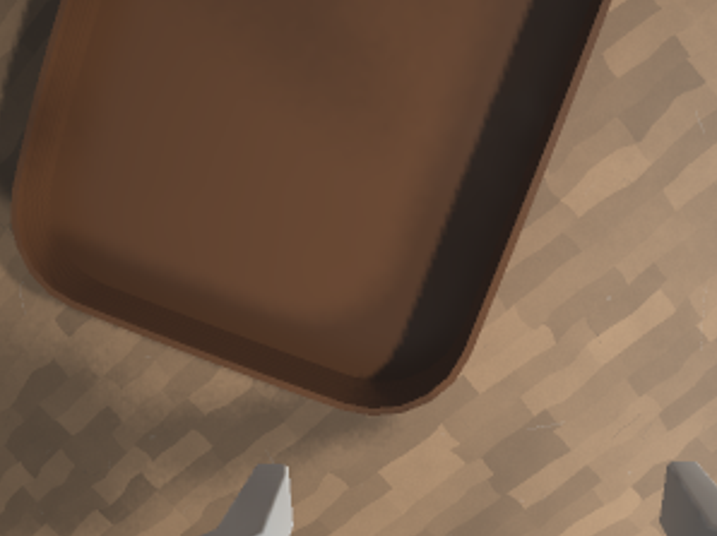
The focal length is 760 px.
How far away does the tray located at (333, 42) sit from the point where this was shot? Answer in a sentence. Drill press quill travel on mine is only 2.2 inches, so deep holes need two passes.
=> In camera coordinates, the tray located at (333, 42) has a depth of 8.4 inches.
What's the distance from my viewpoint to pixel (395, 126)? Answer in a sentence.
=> The camera sees pixel (395, 126) at a depth of 8.5 inches.
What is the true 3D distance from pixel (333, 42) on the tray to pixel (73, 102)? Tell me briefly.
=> Straight-line distance, pixel (333, 42) on the tray to pixel (73, 102): 3.3 inches.
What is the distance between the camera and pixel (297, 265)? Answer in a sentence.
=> The range from the camera to pixel (297, 265) is 9 inches.
